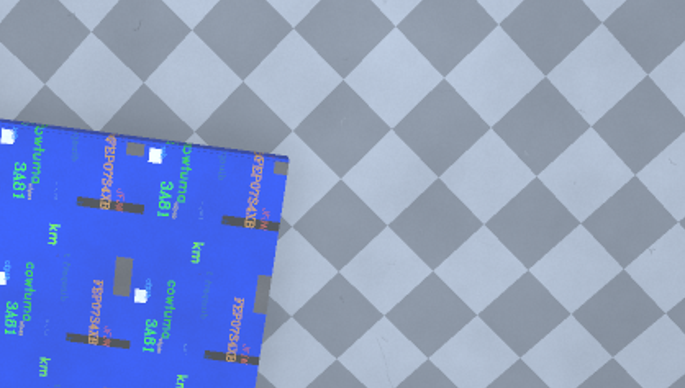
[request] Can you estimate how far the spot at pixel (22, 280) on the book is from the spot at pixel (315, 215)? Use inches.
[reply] 4.4 in.
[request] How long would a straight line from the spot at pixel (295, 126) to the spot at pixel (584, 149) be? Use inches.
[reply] 4.1 in.
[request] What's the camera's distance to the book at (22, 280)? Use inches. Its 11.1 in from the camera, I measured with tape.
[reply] 11.1 in.
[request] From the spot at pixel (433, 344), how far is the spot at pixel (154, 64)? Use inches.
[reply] 5.9 in.
